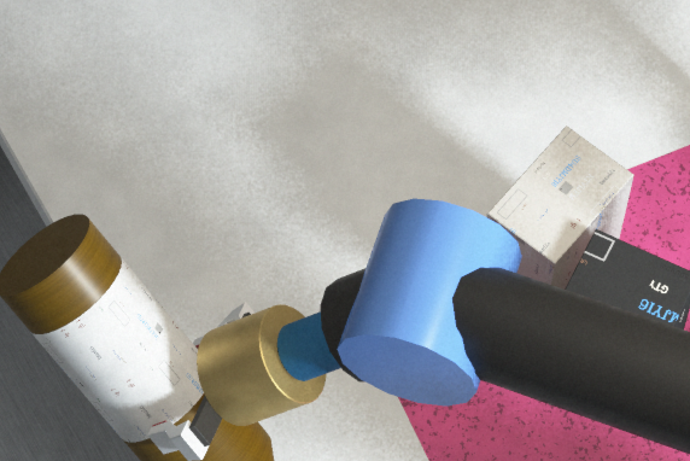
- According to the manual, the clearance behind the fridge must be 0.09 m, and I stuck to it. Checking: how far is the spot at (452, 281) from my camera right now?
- Around 2.68 m
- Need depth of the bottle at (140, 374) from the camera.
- Around 2.81 m
